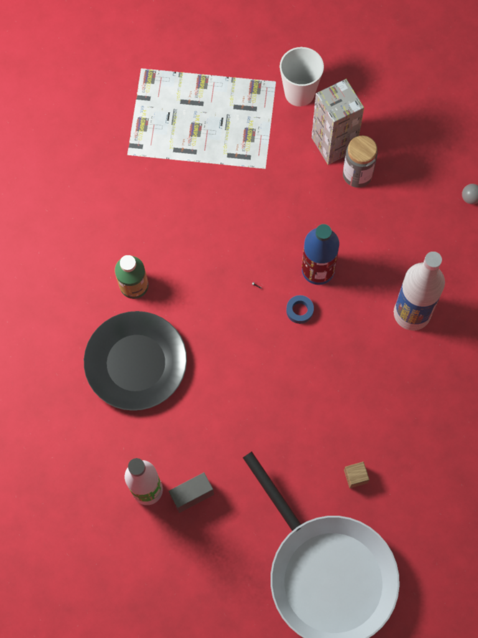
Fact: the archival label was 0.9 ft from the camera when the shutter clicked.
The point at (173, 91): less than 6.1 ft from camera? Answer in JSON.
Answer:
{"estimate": false}
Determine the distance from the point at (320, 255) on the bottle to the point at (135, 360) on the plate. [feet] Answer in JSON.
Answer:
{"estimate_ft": 1.4}
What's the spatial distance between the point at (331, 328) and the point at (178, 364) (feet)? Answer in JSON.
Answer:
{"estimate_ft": 1}
